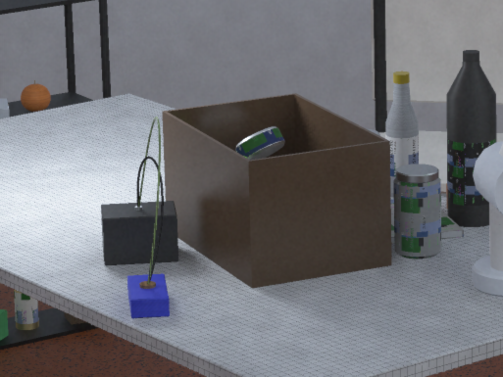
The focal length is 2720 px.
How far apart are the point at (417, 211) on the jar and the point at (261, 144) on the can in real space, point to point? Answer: 0.32 m
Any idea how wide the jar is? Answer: 0.08 m
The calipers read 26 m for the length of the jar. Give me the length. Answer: I think there's been a mix-up: it looks like 0.16 m, not 26 m.
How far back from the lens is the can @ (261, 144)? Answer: 4.76 m
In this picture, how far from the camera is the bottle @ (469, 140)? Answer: 4.79 m
